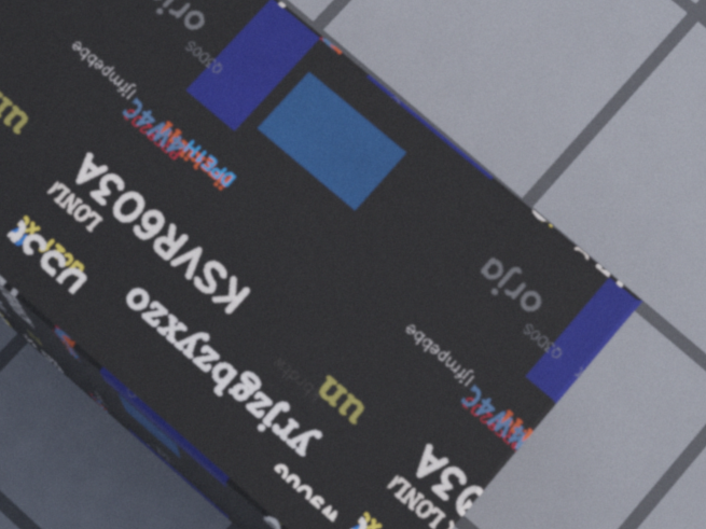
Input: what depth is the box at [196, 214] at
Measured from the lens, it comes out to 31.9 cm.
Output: 31.9 cm
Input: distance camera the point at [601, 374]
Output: 41.5 cm
